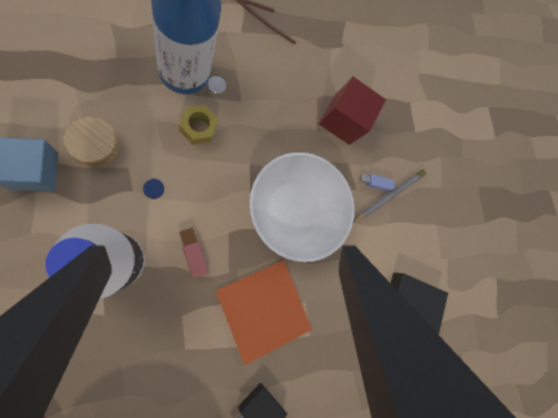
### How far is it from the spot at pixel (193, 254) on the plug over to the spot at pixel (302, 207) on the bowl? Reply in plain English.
The distance is about 0.141 meters.

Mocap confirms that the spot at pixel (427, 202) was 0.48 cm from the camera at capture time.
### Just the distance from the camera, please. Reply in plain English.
0.48 cm can't be right. It looks like about 0.481 meters.

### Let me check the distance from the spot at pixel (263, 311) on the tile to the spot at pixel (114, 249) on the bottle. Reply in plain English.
0.199 meters or so.

